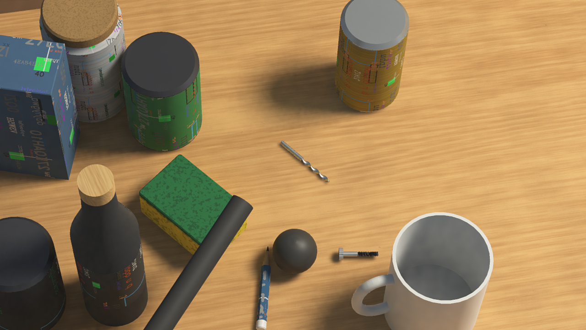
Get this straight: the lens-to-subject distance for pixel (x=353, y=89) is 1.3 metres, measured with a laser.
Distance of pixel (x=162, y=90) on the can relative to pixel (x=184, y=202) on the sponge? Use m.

0.1 metres.

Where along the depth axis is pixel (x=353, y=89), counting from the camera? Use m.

1.3 metres.

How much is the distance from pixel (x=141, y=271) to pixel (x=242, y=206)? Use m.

0.1 metres.

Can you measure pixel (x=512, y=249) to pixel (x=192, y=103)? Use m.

0.3 metres.

